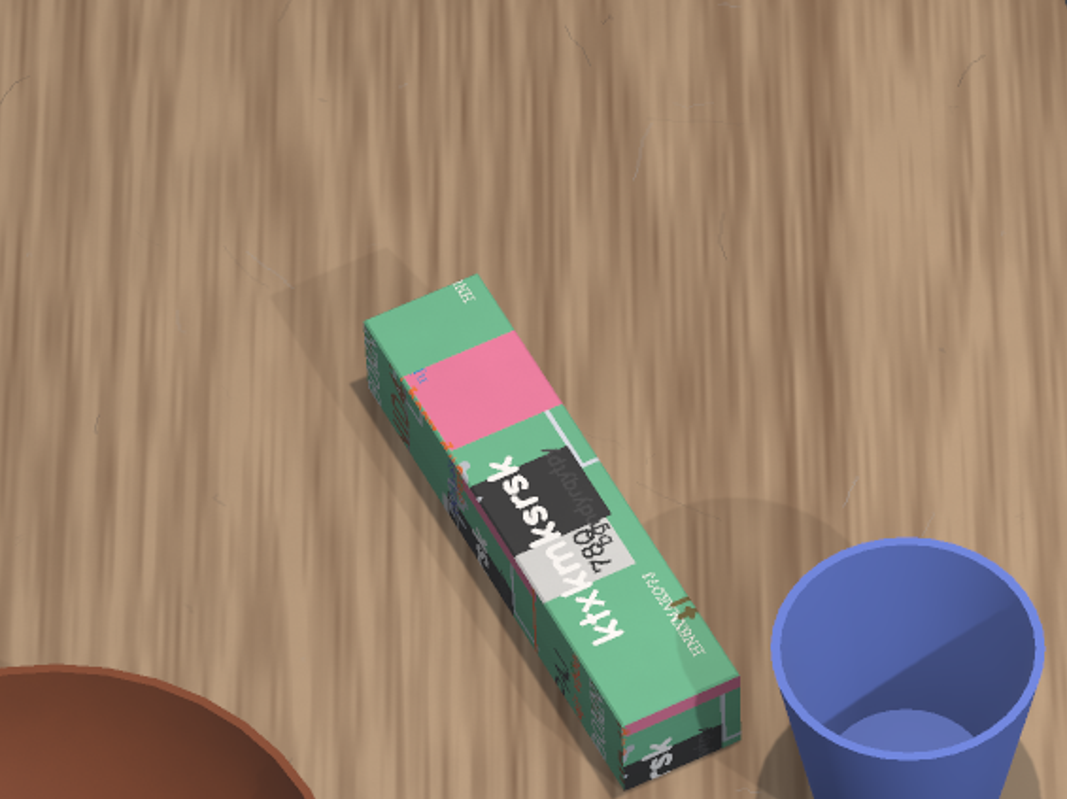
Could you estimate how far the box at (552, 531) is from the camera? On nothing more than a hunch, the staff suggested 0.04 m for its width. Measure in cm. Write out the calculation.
Real size ≈ 5.1 cm
Opposite edges: (485, 572), (616, 489)
Size in pixels = sqrt((616 - 485)^2 + (572 - 489)^2) = 155 px
Focal length ≈ 7970 px
Depth = focal length * real size / size in pixels = 7970 * 5.1 / 155 = 262.2 cm
